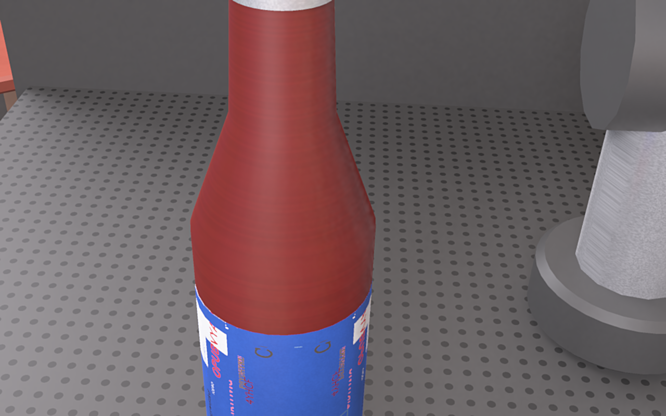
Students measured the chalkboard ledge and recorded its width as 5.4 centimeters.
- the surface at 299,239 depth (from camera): 23.3 centimeters
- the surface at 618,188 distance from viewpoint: 37 centimeters
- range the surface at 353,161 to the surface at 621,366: 21.9 centimeters
